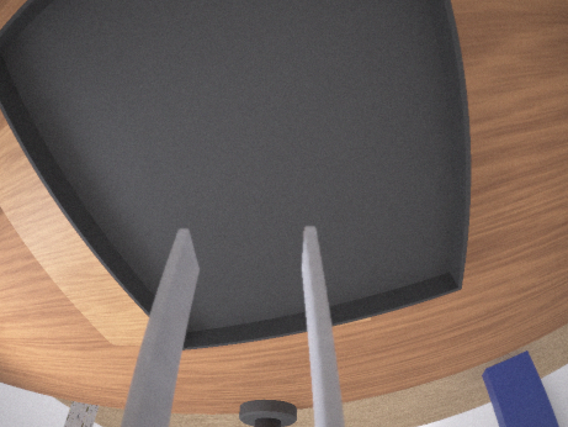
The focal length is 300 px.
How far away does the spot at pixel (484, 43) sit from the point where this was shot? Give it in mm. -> 130
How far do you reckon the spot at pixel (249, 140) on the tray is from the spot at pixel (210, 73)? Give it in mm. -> 43
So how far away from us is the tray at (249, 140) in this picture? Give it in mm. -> 162
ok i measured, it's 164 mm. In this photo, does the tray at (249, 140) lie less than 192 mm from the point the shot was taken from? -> Yes
